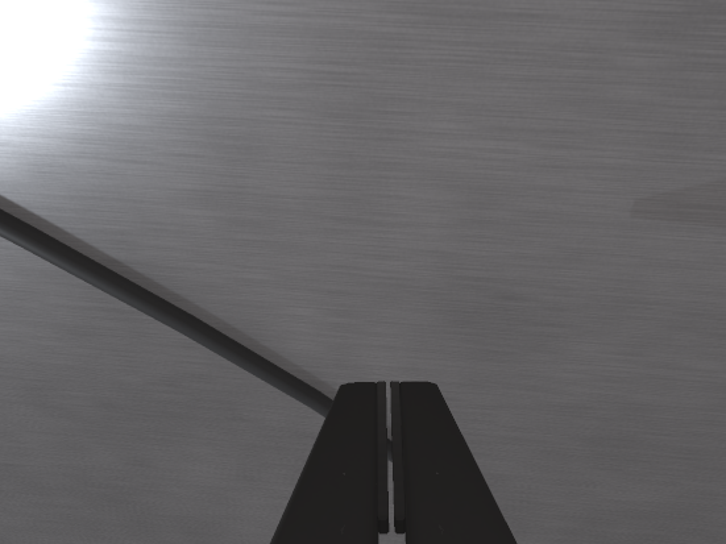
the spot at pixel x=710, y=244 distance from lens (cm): 12
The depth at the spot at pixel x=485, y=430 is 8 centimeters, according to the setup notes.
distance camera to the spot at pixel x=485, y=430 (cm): 8
